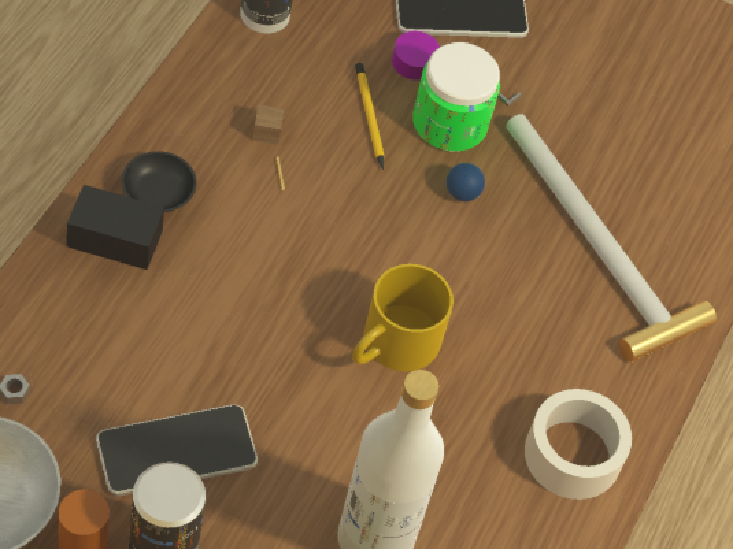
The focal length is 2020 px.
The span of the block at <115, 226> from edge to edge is 9 cm.
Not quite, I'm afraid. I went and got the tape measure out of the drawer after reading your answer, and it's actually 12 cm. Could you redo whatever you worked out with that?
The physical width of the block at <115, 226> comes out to 12 cm.
